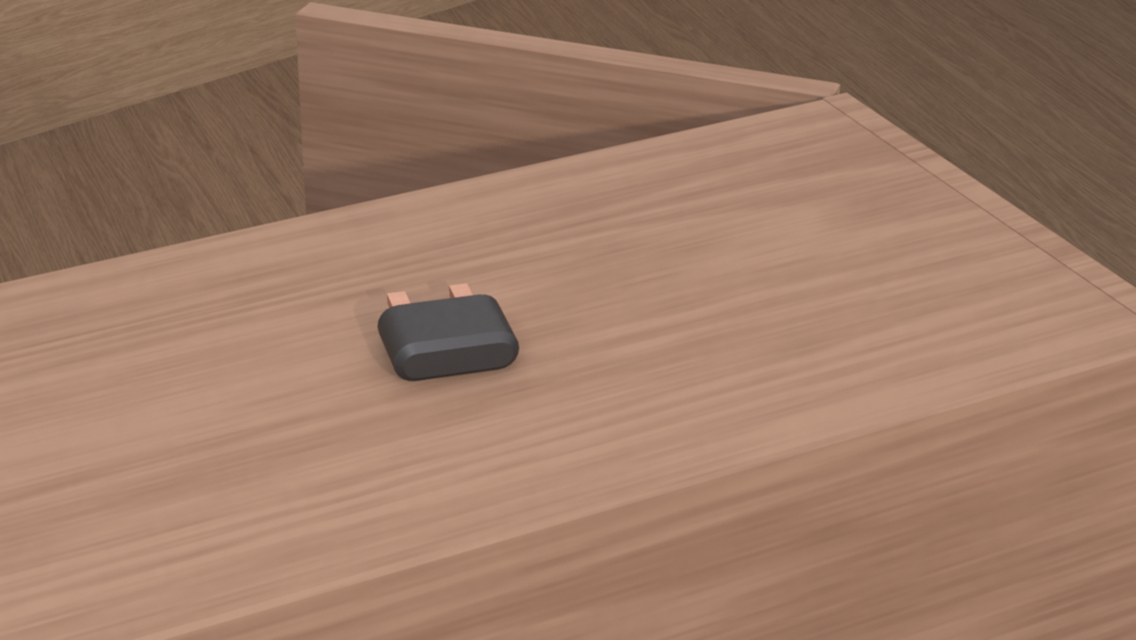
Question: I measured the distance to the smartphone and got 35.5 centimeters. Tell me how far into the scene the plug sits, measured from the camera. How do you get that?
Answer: Physical size ≈ 4.2 cm
Endpoints: (381, 340), (507, 322)
Size in pixels = √((507 − 381)² + (340 − 322)²) = 127 px
Focal length ≈ 2430 px
Distance = focal length × physical size / size in pixels = 2430 × 4.2 / 127 = 80.4 cm
